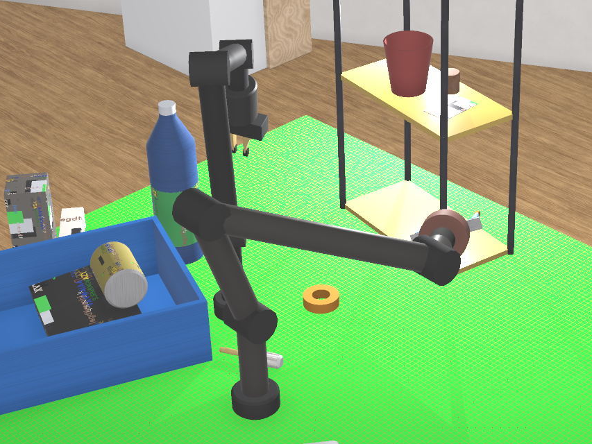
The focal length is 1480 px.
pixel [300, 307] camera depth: 2.59 meters
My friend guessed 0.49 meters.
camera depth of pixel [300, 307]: 2.59 meters
